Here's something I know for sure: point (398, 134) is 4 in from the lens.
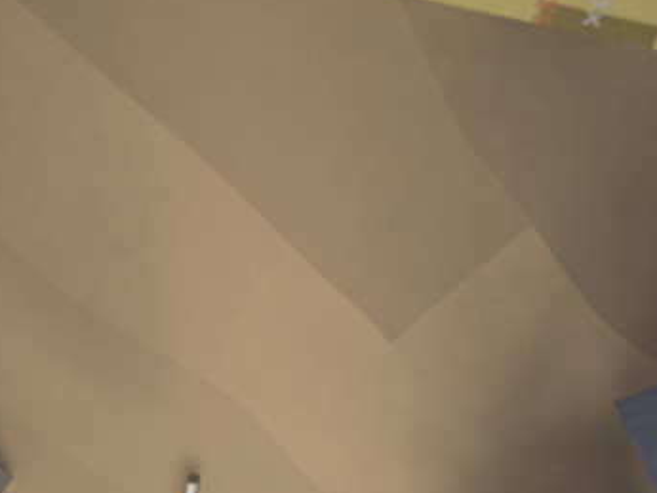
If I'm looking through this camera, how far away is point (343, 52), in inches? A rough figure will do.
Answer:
4 in
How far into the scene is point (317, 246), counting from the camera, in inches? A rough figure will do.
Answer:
4 in
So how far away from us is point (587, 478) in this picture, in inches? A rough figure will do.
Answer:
5 in
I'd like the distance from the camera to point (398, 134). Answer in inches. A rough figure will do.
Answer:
4 in
